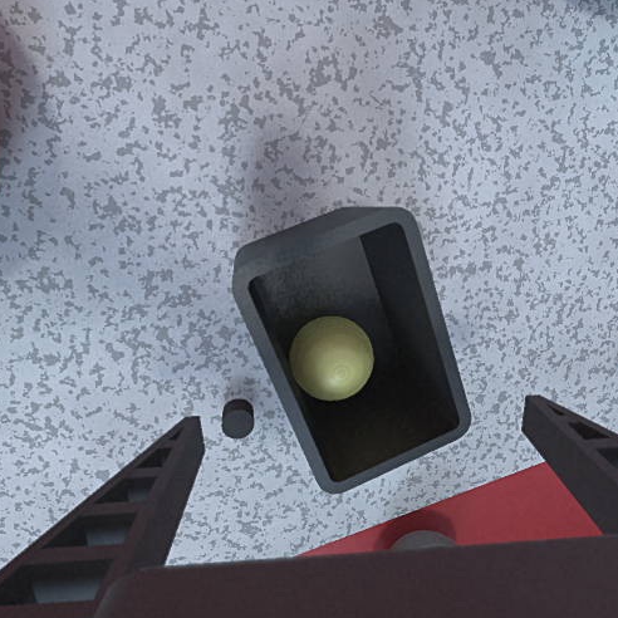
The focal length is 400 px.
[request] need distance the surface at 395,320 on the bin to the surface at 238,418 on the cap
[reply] Approximately 9.2 cm.
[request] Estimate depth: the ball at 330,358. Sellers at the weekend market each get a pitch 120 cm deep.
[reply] Approximately 17.1 cm.
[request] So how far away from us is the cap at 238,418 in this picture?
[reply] Approximately 20.1 cm.
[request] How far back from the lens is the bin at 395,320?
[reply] Approximately 19.7 cm.
